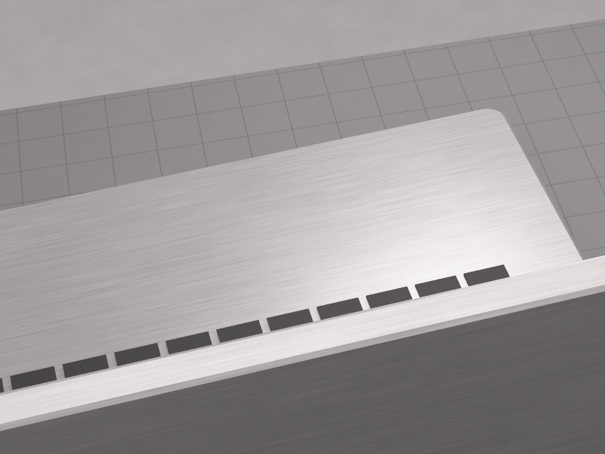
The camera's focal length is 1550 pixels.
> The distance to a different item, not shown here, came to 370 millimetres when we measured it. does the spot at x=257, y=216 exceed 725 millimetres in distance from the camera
Nope.
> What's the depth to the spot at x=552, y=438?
About 380 millimetres.
